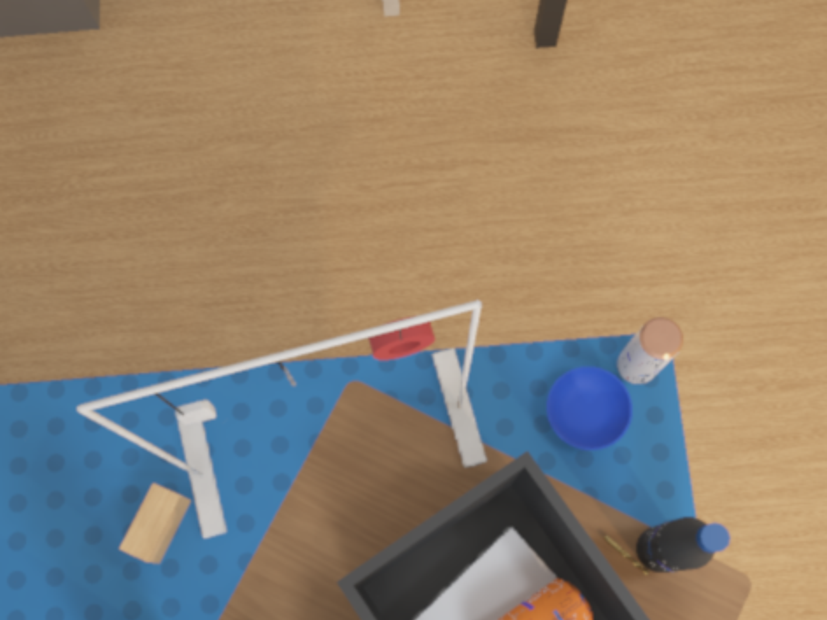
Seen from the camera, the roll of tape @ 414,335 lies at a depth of 32.4 in.
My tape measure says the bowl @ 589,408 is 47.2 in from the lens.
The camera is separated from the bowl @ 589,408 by 47.2 in.
